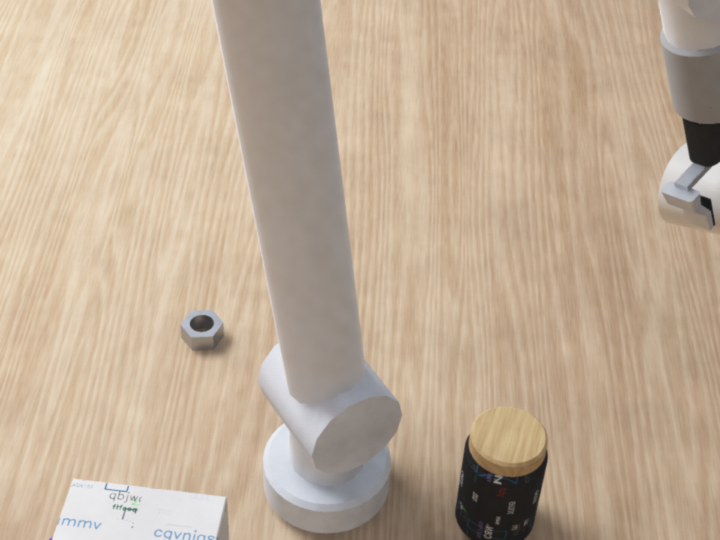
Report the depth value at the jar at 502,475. 92.1 centimeters.
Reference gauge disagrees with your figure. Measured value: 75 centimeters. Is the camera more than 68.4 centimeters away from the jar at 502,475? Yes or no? Yes.
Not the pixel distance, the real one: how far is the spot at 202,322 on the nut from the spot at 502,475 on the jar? 27.2 centimeters.
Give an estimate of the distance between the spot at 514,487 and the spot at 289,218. 23.2 centimeters.
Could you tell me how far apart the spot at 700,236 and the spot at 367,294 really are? 27.3 centimeters.
